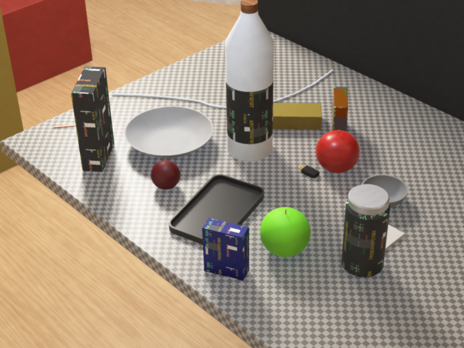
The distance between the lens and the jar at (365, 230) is 134 cm.
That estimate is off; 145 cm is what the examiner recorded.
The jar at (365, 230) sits 145 cm from the camera.
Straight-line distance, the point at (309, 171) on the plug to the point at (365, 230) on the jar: 33 cm.
